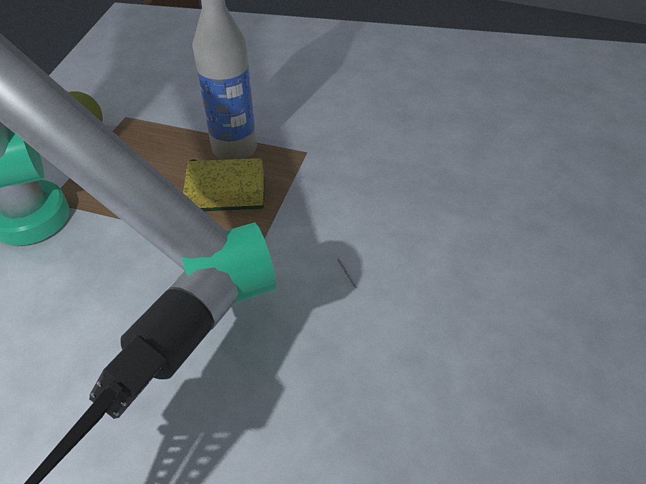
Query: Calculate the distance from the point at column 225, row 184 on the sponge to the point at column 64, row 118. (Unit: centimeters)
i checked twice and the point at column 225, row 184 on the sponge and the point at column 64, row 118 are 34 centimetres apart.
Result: 34 centimetres
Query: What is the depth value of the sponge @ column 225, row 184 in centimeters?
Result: 87.9 centimetres
